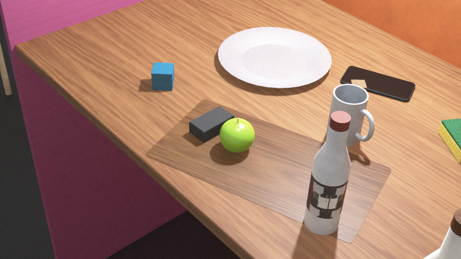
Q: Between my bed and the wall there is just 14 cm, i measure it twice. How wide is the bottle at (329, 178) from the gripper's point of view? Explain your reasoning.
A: Depth ≈ 96.8 cm
Edge pixels: (312, 169), (348, 176)
Size in pixels = √((348 − 312)² + (176 − 169)²) = 37 px
Focal length ≈ 610 px
Actual size = depth × size in pixels / focal length = 96.8 × 37 / 610 = 5.9 cm
